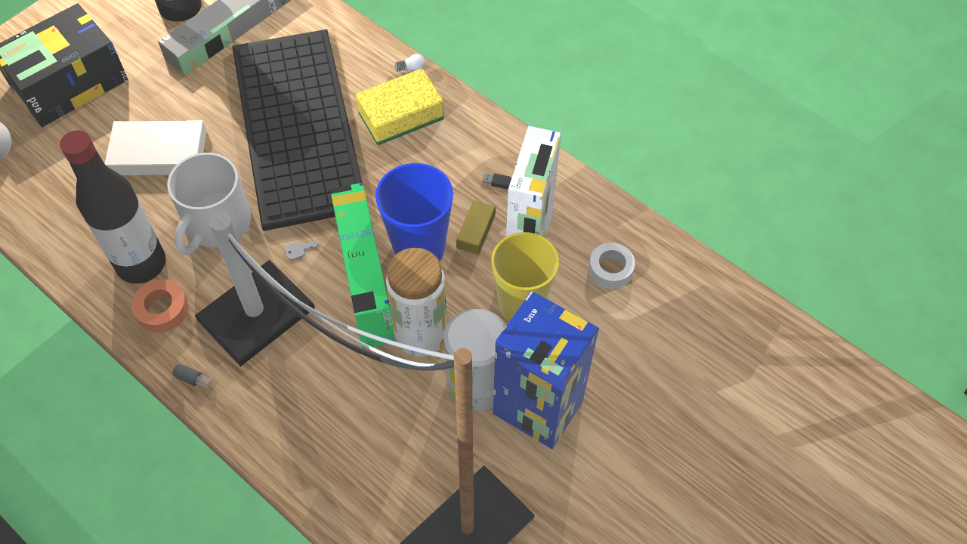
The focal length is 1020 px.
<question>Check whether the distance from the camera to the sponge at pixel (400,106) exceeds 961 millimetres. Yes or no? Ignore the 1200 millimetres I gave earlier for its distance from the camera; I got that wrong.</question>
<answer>yes</answer>
